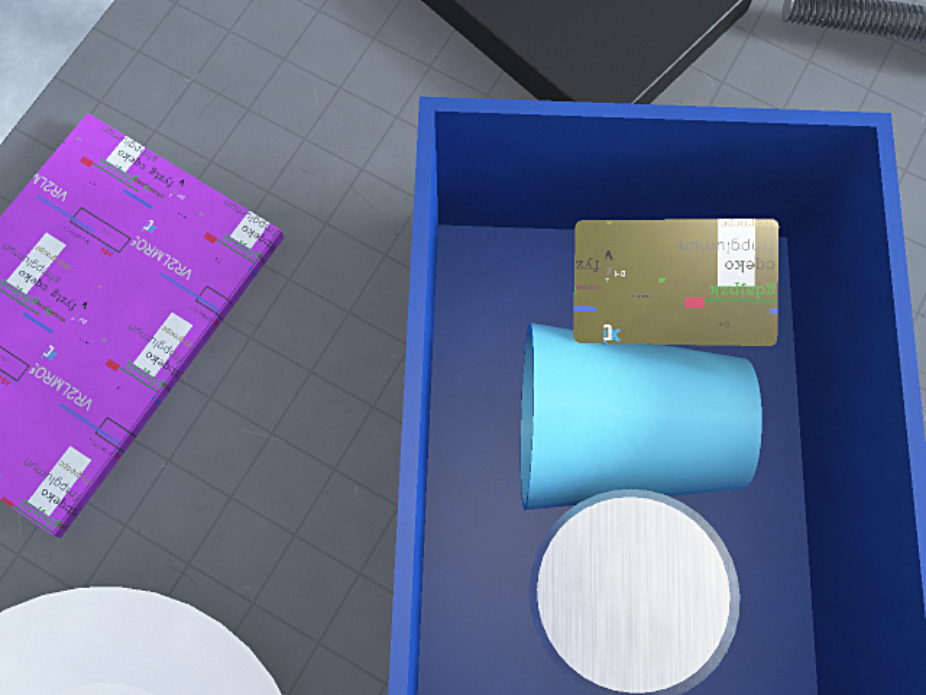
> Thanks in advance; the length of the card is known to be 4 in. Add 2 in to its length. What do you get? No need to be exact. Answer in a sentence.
Going by the figure you gave, it's 6 in.
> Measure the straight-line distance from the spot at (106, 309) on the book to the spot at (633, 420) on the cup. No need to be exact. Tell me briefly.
Straight line: 13 in.
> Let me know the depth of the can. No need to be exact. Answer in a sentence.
It's 19 in away.
